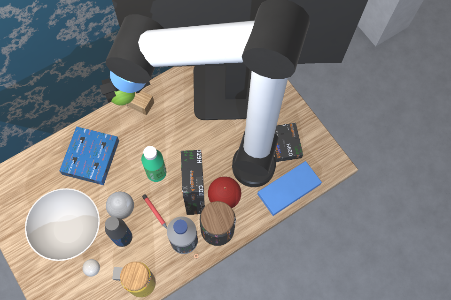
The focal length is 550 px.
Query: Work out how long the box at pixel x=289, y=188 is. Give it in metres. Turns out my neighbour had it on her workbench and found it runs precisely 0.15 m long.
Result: 0.15 metres.
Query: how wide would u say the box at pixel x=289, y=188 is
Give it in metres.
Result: 0.07 metres.
